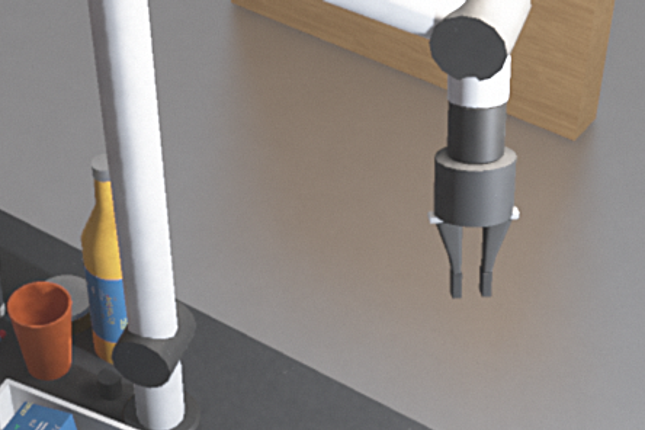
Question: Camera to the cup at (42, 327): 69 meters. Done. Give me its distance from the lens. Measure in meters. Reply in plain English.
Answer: It looks closer to 2.11 meters, so I'd double-check that 69 meters.

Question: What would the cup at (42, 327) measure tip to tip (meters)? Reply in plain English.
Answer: That's around 0.12 meters.

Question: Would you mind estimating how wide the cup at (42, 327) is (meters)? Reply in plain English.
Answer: Probably around 0.07 meters.

